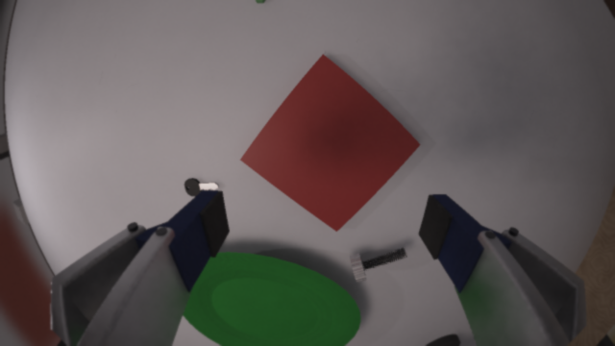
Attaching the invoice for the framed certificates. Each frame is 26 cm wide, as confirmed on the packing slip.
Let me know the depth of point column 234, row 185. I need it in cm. 19.6 cm.
